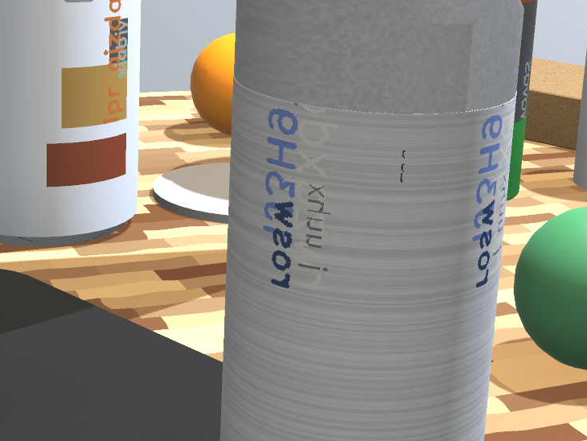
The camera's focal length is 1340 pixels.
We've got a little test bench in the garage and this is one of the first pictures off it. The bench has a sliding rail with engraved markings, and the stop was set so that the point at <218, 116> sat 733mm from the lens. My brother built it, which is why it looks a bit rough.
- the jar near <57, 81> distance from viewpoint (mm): 538
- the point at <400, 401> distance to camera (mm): 313
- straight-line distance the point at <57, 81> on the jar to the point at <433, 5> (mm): 280
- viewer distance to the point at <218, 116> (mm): 733
